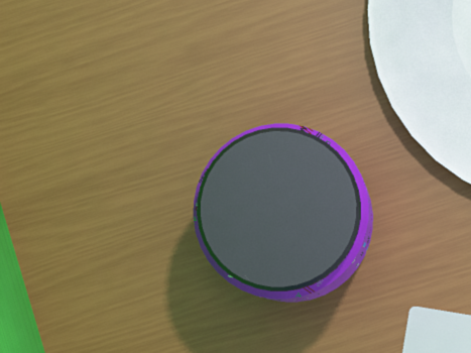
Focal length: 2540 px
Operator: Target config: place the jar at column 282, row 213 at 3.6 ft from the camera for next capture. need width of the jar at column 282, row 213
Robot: approx. 0.3 ft
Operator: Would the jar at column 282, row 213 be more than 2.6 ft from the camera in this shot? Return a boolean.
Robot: true
